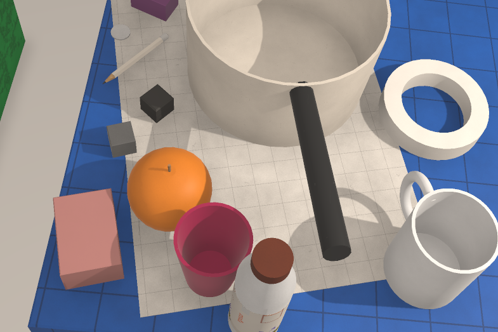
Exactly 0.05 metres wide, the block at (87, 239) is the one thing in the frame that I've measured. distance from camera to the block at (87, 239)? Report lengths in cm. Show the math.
Real span: about 5.0 cm (your figure)
Opposite edges: (57, 243), (117, 234)
Apparent span = sqrt((117 - 57)^2 + (243 - 234)^2) = 61 px
Focal length: about 690 px
Depth = focal length * real span / apparent span = 690 * 5.0 / 61 = 56.6 cm
